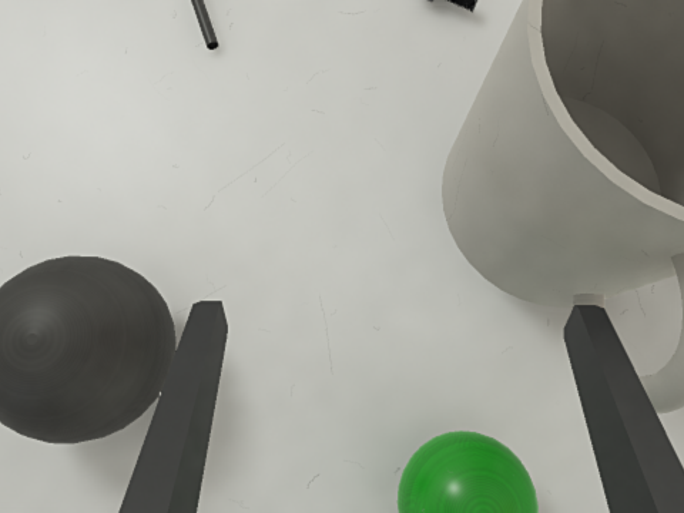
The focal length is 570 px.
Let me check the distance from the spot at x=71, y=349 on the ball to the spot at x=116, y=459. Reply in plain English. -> About 6.5 cm, straight-line.
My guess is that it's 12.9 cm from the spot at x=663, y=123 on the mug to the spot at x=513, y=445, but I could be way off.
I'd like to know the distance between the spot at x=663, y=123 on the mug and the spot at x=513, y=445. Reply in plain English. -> Straight line: 13 cm.
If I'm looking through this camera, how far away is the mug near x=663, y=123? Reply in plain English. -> Somewhere near 20.6 cm.
